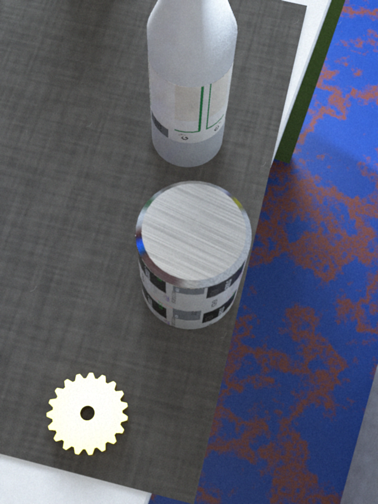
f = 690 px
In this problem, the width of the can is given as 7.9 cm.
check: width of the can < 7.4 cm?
No.
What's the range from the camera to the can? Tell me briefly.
It's 47.7 cm away.
